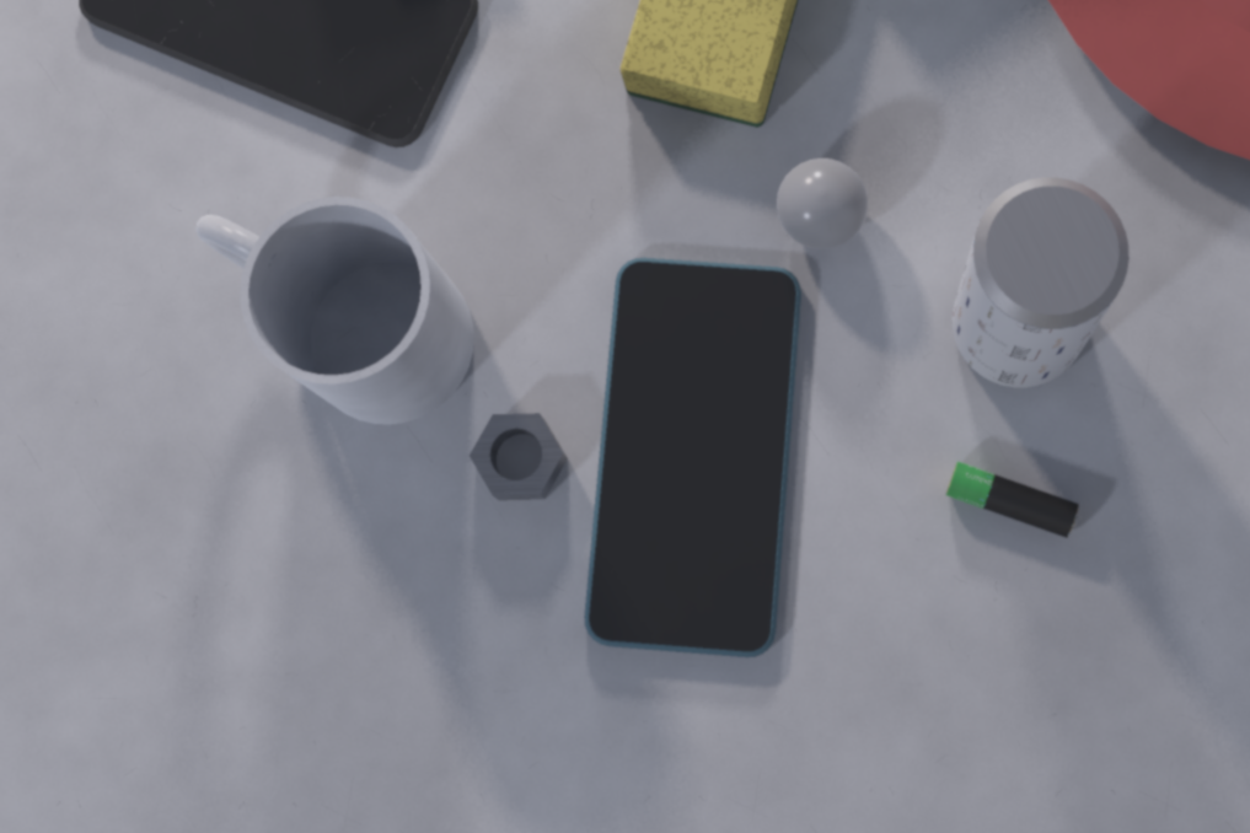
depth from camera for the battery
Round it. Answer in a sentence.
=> The distance from the camera to the battery is 84 cm.
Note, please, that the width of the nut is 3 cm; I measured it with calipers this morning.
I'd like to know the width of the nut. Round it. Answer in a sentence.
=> In reality, the nut is 3 cm wide.
